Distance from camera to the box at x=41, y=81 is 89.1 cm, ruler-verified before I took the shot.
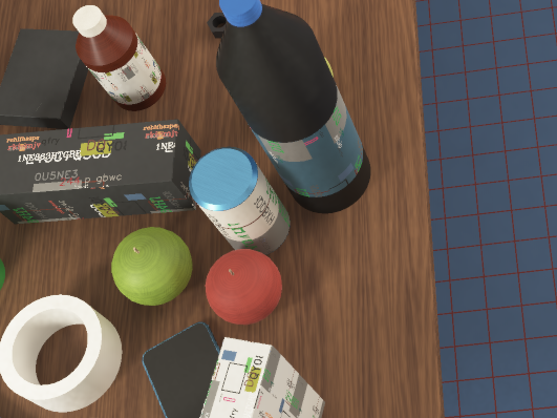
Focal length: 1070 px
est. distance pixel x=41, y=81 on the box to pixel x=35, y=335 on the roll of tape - 22.2 cm.
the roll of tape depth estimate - 79.4 cm.
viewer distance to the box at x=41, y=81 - 89.1 cm.
